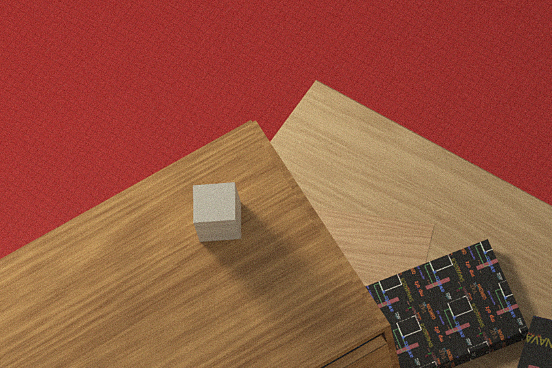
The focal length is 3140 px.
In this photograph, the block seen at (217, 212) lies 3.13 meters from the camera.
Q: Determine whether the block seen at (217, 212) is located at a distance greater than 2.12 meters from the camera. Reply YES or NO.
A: YES.
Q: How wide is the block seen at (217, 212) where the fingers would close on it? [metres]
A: 0.05
